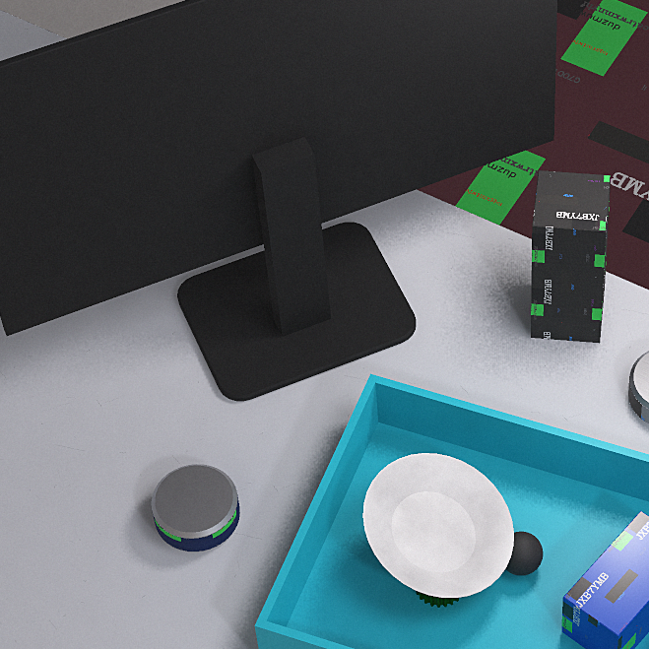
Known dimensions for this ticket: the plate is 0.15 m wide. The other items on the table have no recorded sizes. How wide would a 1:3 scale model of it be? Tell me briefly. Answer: That comes to 0.05 m.
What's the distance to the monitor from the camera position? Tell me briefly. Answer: The camera is 2.3 m from the monitor.
